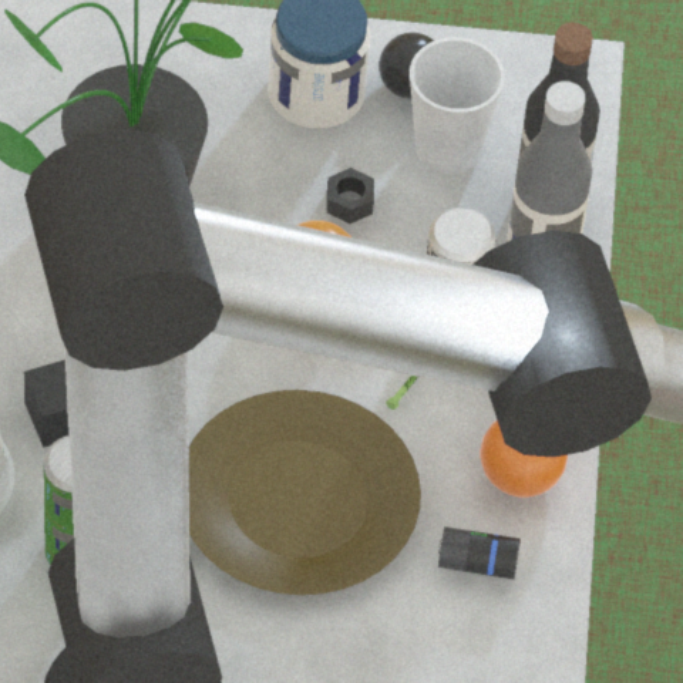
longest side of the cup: 0.4 ft.
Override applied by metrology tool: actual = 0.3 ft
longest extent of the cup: 0.3 ft.
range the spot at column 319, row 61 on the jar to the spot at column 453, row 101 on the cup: 0.3 ft.
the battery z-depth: 8.8 ft.
